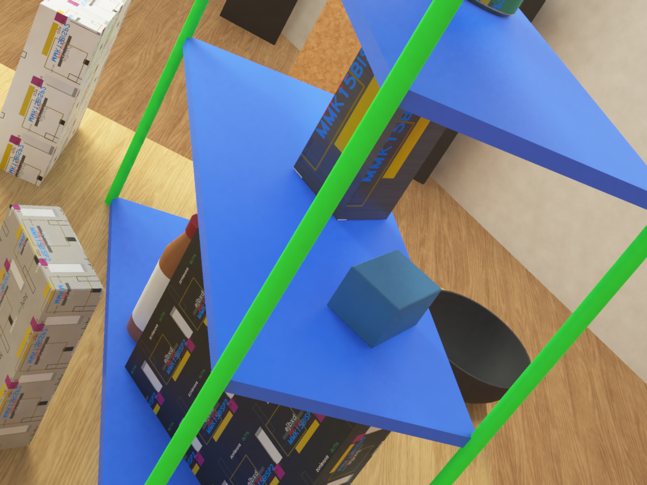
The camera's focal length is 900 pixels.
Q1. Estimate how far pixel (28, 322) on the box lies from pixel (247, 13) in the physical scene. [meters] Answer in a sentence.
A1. They're about 3.688 m apart.

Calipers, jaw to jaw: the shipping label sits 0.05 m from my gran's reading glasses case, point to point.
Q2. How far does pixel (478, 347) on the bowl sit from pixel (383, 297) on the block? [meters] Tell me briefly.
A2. ~0.514 m

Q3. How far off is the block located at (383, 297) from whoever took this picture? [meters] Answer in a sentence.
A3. That's 0.623 m.

